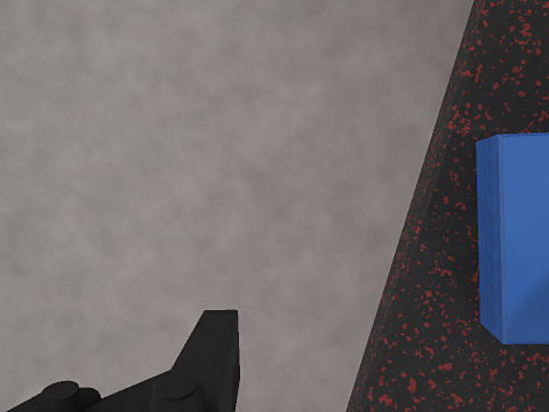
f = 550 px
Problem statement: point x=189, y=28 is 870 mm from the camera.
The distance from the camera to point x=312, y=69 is 850 mm.
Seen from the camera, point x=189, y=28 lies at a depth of 870 mm.
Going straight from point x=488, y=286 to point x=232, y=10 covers 788 mm.
